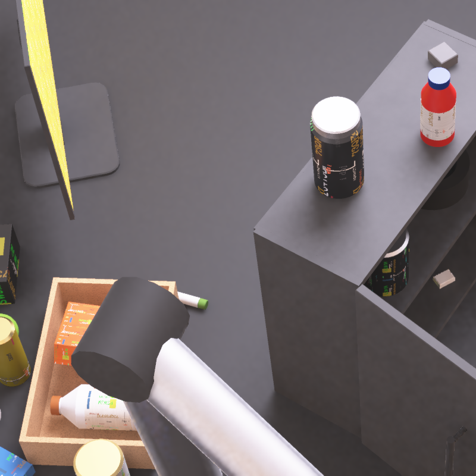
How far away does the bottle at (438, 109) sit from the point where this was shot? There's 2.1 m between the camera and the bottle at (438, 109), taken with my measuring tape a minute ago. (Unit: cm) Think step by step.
Depth = 210.0 cm (your figure)
Answer: 210.0 cm
